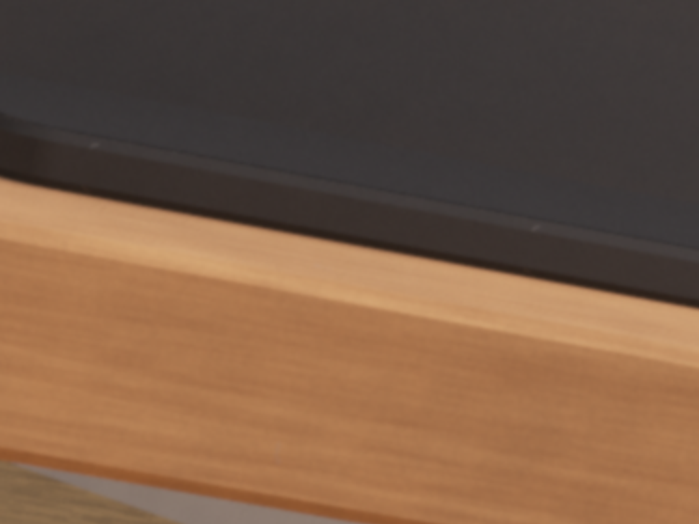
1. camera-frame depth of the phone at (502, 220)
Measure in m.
0.583 m
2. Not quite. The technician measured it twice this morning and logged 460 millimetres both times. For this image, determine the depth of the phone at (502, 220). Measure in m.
0.46 m
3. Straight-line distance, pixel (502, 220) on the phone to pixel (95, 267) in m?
0.058 m
